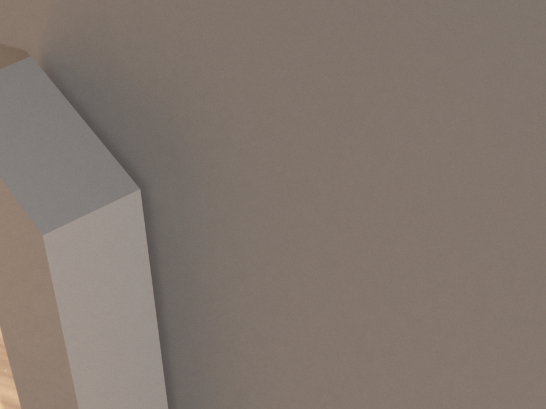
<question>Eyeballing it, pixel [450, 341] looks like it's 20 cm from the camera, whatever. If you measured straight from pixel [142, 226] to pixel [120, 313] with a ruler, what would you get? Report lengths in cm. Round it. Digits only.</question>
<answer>3</answer>
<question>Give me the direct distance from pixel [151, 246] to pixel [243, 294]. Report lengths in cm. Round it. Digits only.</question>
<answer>5</answer>
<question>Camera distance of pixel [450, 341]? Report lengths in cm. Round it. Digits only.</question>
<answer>23</answer>
